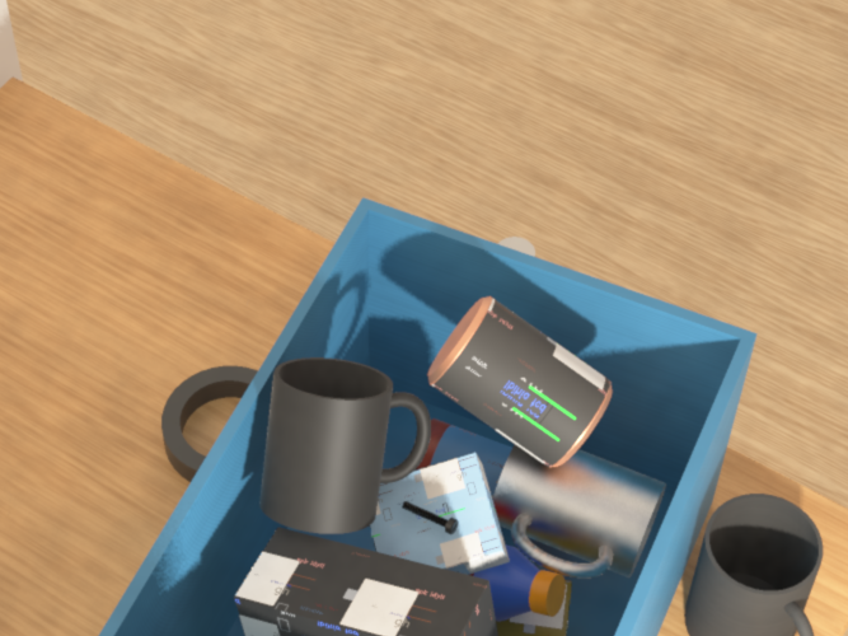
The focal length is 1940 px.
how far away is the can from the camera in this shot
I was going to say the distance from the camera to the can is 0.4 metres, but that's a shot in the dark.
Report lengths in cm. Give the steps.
Real size ≈ 11.5 cm
Opposite edges: (452, 334), (590, 431)
Size in pixels = √((590 − 452)² + (431 − 334)²) = 169 px
Distance = focal length × real size / size in pixels = 1940 × 11.5 / 169 = 132.0 cm
